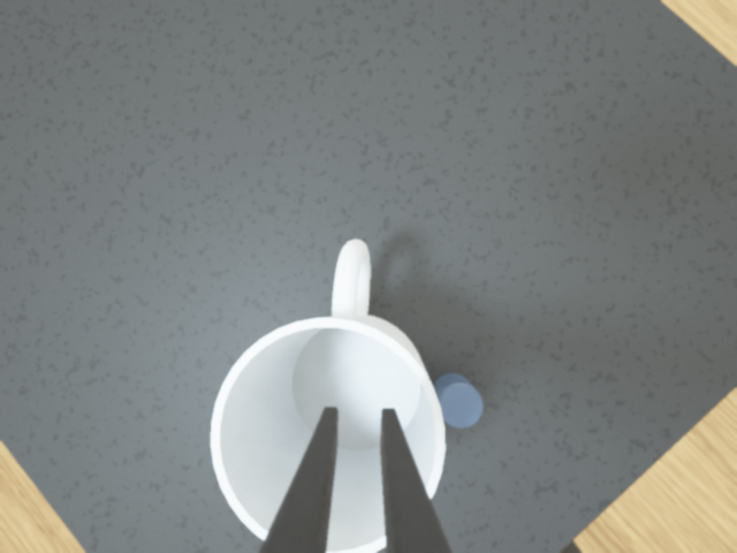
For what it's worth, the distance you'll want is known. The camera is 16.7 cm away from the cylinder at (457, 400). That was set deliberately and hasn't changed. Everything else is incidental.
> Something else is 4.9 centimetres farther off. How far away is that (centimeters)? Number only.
21.6
